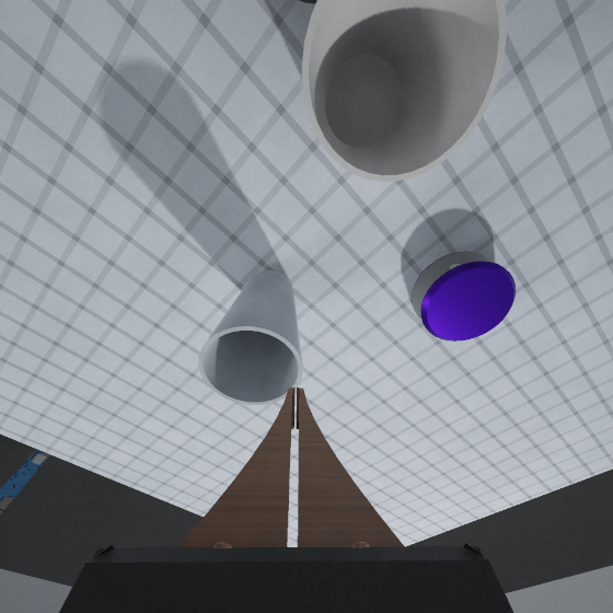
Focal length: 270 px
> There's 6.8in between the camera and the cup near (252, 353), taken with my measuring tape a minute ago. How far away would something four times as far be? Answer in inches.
27.2
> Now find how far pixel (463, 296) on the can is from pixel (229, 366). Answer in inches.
6
